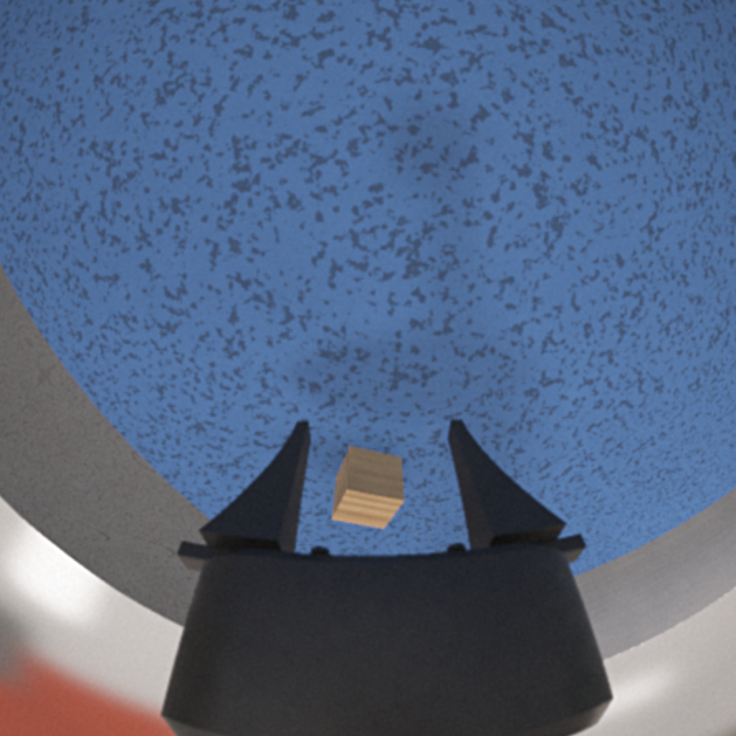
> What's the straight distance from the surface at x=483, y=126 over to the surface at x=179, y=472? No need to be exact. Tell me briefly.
Roughly 29 centimetres in a straight line.
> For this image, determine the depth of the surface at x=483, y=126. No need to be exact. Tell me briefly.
It's roughly 11 centimetres from the lens.
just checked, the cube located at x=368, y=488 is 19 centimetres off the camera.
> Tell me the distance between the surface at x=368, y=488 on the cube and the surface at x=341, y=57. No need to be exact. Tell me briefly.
It comes to 21 centimetres.
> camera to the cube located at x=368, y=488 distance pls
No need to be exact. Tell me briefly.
It's 19 centimetres away.
